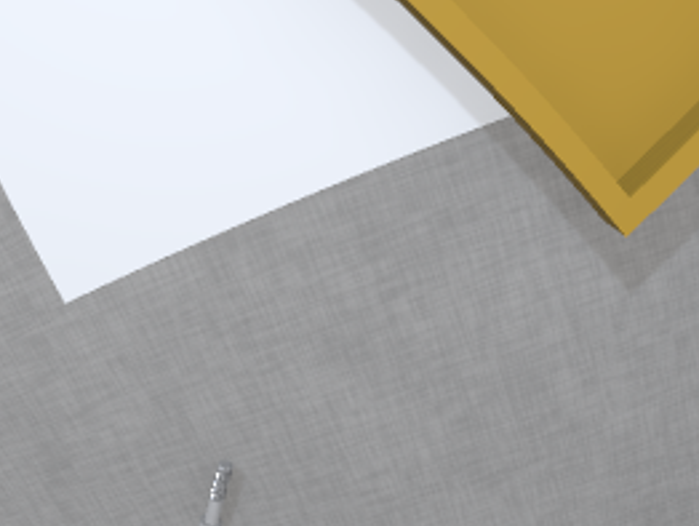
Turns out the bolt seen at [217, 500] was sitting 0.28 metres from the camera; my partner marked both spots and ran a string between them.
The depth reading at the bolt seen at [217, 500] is 0.28 metres.
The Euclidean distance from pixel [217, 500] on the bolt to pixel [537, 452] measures 0.13 metres.
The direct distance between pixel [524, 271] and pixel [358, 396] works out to 0.077 metres.
